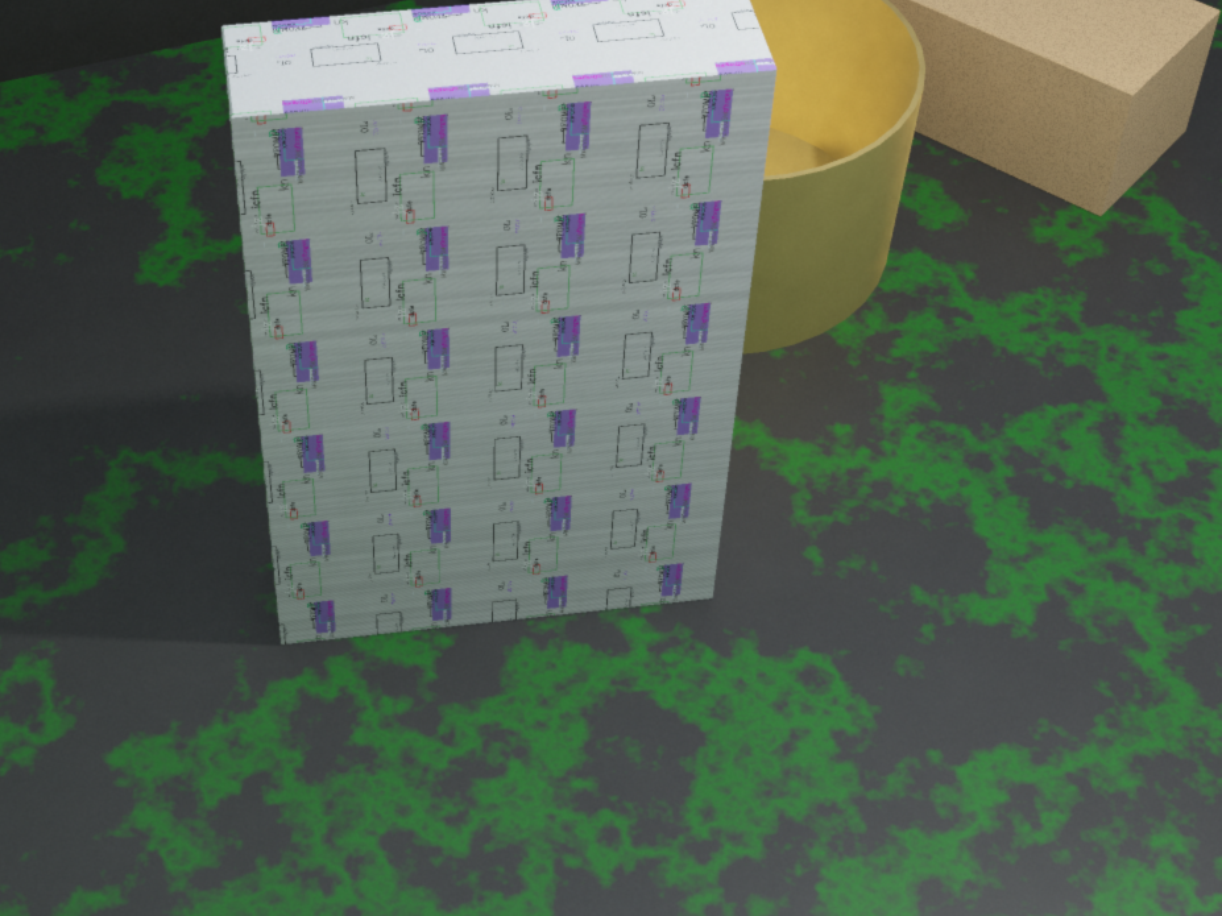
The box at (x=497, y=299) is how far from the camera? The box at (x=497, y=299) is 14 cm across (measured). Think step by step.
Physical size ≈ 14.0 cm (given)
Opposite edges: (250, 335), (749, 287)
Size in pixels = √((749 − 250)² + (335 − 287)²) = 501 px
Focal length ≈ 2230 px
Depth = focal length × physical size / size in pixels = 2230 × 14.0 / 501 = 62.3 cm
